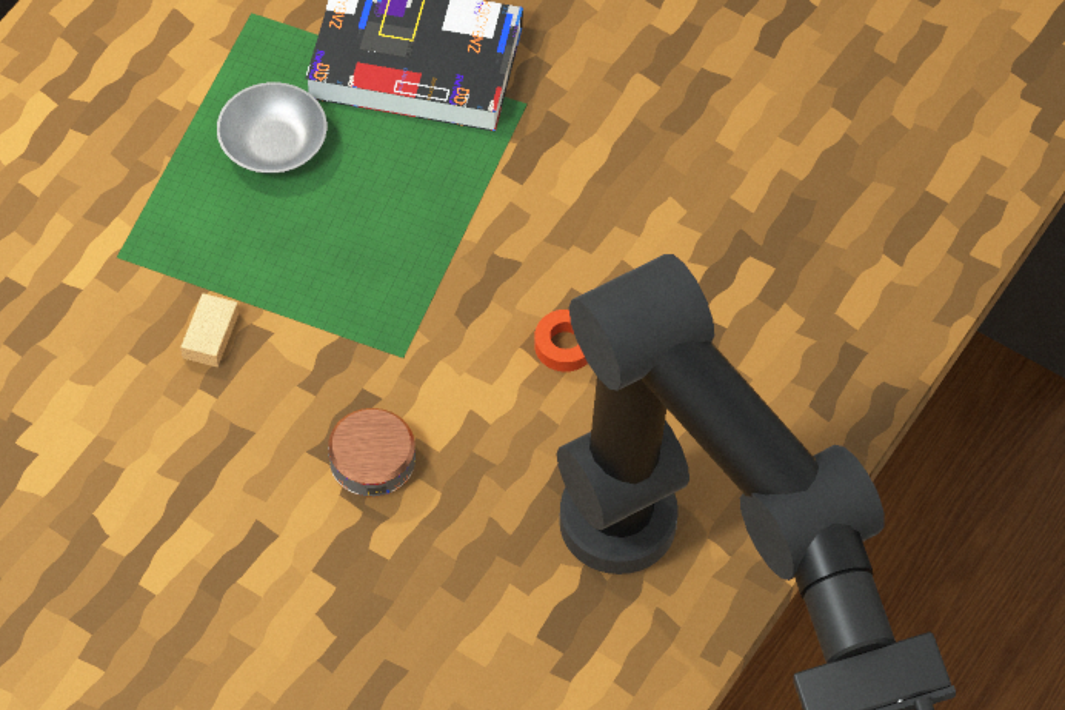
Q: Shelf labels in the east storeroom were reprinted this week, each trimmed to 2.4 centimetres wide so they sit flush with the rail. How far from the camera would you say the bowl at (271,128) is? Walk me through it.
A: Real span ≈ 11.3 cm
Edges: (217, 127), (325, 127)
Span in the image = 325 - 217 = 108 px
Focal length ≈ 2970 px
Depth = focal length × real span / span in the image = 2970 × 11.3 / 108 = 310.8 cm
